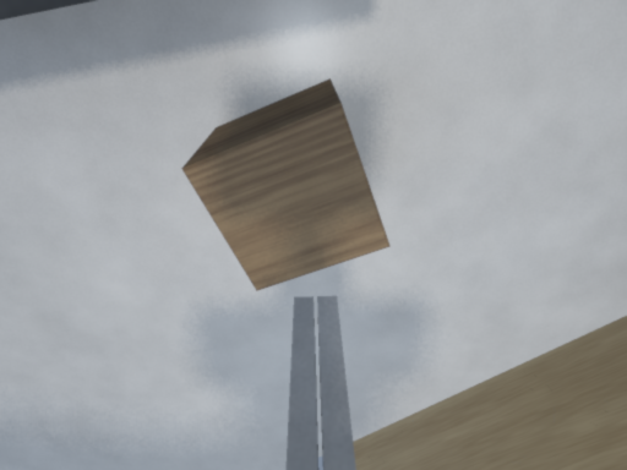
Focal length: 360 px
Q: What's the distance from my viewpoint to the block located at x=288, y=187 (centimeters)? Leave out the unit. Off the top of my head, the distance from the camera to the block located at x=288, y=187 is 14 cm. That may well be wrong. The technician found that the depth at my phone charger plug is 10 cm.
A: 10.9
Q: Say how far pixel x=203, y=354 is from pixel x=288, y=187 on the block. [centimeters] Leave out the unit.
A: 14.7
